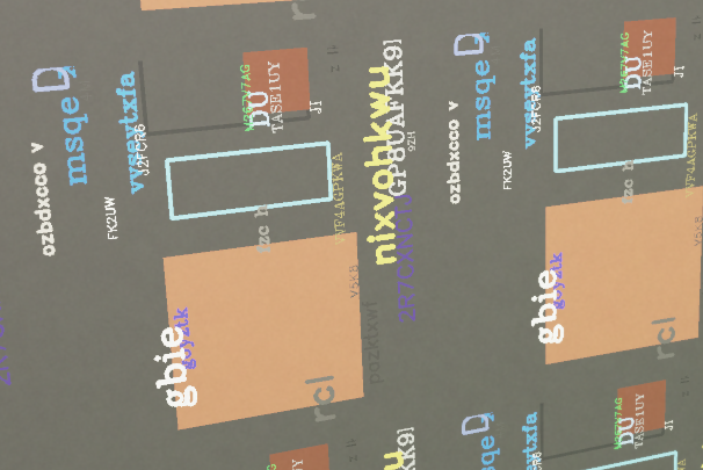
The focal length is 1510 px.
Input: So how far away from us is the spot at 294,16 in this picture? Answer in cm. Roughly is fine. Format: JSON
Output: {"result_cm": 25}
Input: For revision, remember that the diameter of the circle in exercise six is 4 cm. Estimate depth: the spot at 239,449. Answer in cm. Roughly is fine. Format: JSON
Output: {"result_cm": 27}
